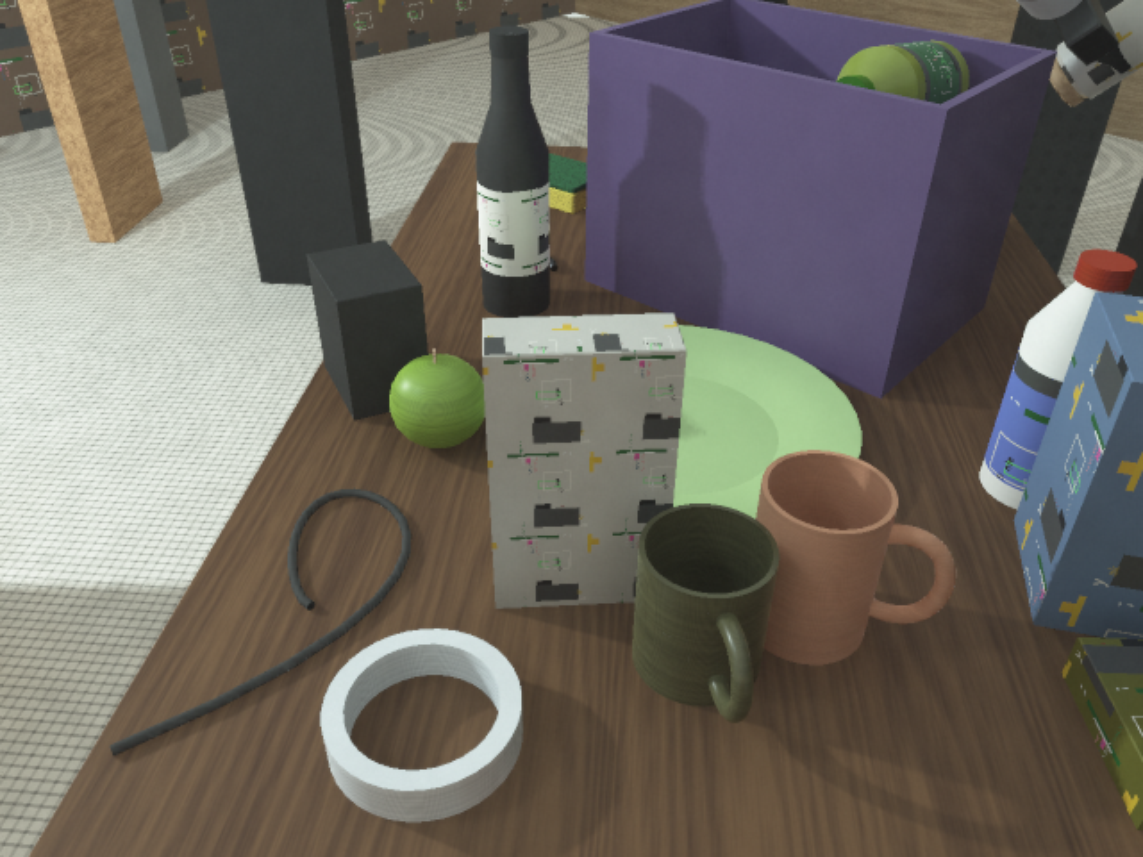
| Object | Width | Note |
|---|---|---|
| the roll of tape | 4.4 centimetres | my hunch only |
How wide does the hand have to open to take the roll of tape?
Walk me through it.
Depth ~ 45.9 cm
Edge pixels: (322, 724), (522, 724)
Size in pixels = 522 - 322 = 200 px
Focal length ~ 960 px
True size = depth * size in pixels / focal length = 45.9 * 200 / 960 = 9.6 cm
